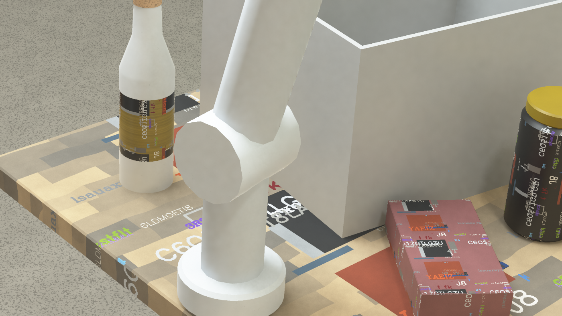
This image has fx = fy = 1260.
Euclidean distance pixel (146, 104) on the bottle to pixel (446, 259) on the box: 354 mm
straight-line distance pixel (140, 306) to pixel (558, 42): 1233 mm
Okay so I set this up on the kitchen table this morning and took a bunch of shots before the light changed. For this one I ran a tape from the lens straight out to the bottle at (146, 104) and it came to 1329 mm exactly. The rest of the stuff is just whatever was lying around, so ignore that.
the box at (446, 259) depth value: 1239 mm
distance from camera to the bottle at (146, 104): 1329 mm
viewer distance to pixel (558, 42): 1382 mm
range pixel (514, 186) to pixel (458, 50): 160 mm
